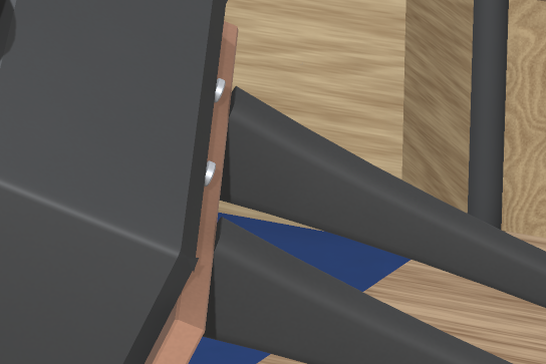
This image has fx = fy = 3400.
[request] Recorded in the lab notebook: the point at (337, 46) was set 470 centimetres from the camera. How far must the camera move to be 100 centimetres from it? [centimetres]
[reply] 370 centimetres
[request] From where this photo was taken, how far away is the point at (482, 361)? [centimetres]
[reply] roughly 76.1 centimetres
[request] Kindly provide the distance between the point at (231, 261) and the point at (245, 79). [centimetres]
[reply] roughly 404.4 centimetres
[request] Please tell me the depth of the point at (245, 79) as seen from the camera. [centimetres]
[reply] roughly 478.5 centimetres
